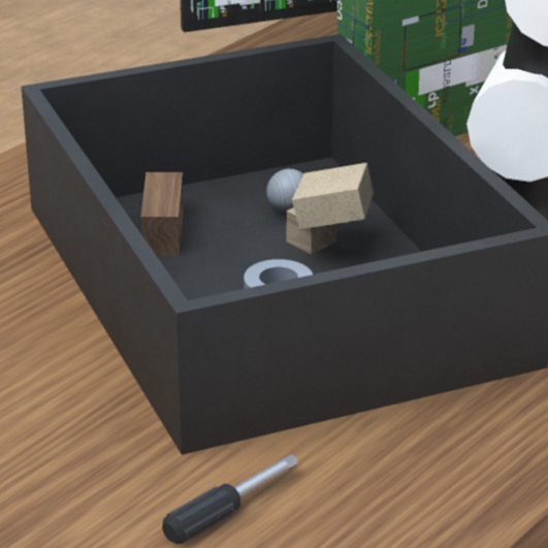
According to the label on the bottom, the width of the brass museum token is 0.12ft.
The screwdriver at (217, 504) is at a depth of 4ft.
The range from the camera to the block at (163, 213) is 5ft.
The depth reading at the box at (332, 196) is 5ft.
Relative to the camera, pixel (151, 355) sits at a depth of 4ft.
